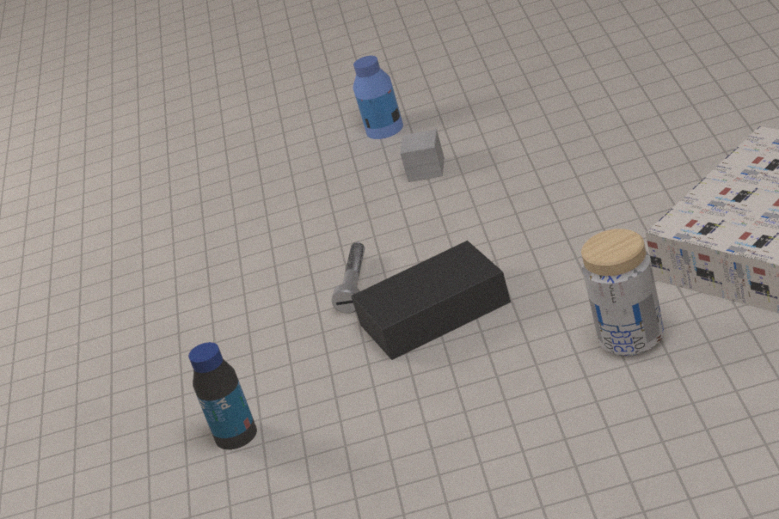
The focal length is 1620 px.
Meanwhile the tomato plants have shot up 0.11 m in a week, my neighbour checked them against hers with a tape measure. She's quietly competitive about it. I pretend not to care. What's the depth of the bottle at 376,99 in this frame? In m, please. roughly 1.95 m
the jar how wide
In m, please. roughly 0.06 m
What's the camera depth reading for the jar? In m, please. roughly 1.46 m
